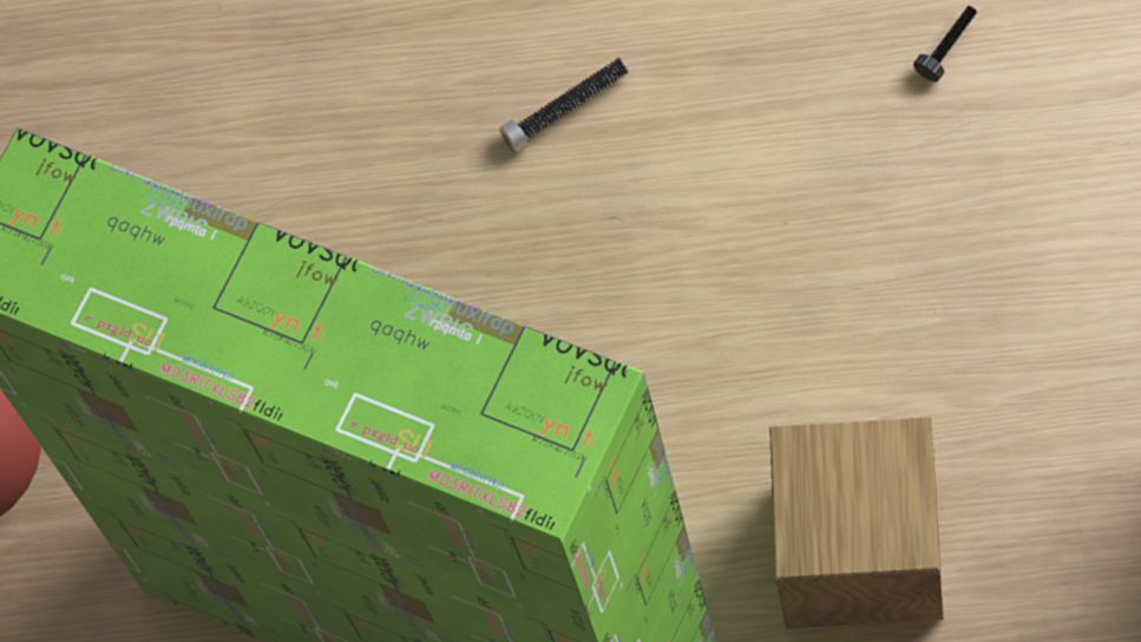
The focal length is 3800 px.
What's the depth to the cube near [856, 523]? Around 52.4 inches.
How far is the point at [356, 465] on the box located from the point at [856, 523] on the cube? I'd say 10.6 inches.
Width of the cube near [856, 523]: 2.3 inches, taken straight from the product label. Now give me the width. You said it's 2.3 inches.
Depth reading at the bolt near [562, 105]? That's 58 inches.
